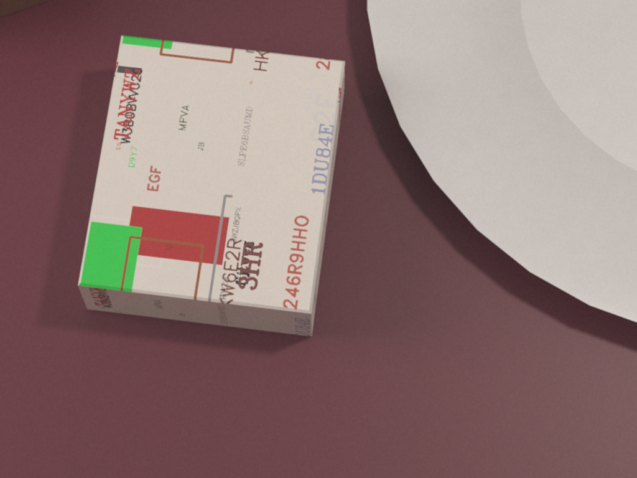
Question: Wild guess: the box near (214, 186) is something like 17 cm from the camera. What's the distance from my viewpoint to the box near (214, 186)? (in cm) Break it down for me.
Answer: Real size ~ 7.7 cm
Endpoints: (98, 169), (329, 200)
Apparent size = sqrt((329 - 98)**2 + (200 - 169)**2) = 233 px
Focal length ~ 1950 px
Distance from the camera = focal length * real size / apparent size = 1950 * 7.7 / 233 = 64.4 cm
